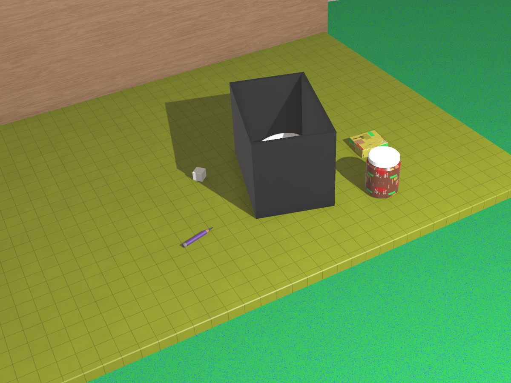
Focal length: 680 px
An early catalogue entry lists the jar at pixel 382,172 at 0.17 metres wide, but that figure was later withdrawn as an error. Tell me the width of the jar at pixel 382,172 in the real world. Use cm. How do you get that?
Distance from the camera ~ 167.4 cm
Edges: (365, 171), (399, 173)
Size in pixels = sqrt((399 - 365)**2 + (173 - 171)**2) = 34 px
Real size = distance from the camera * size in pixels / focal length = 167.4 * 34 / 680 = 8.4 cm
